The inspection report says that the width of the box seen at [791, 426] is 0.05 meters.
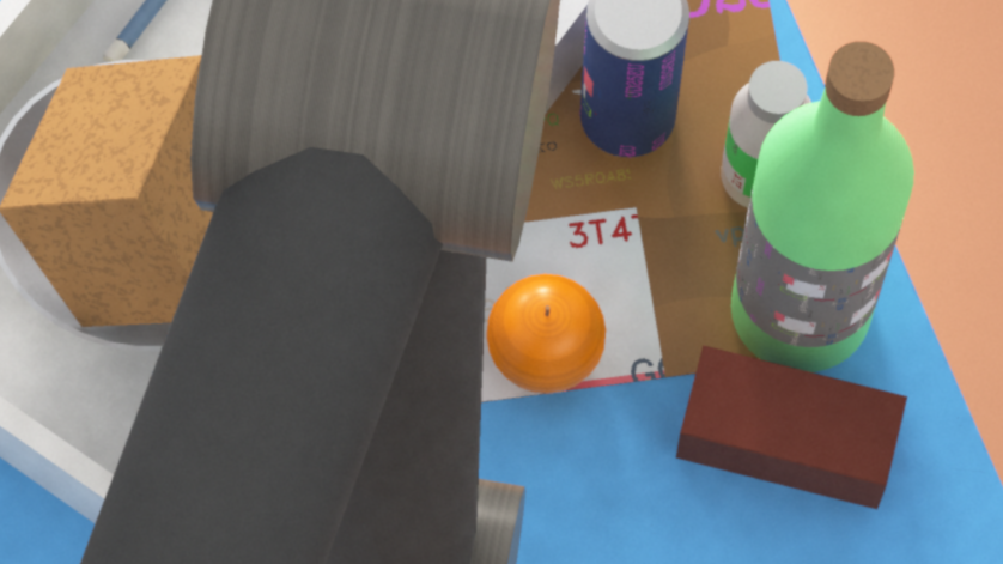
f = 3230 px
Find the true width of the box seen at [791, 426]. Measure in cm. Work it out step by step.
Real size ≈ 5.0 cm (your figure)
Answer: 5.0 cm
